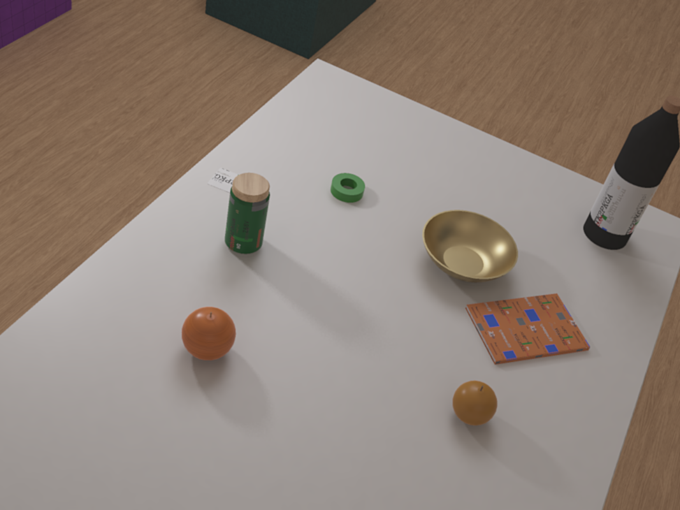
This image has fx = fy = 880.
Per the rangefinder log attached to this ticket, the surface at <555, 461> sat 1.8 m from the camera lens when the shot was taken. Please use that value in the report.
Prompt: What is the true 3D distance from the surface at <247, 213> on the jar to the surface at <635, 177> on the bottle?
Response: About 0.95 m

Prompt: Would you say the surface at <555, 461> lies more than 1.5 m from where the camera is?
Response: Yes

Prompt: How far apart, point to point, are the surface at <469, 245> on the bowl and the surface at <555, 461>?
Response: About 0.62 m

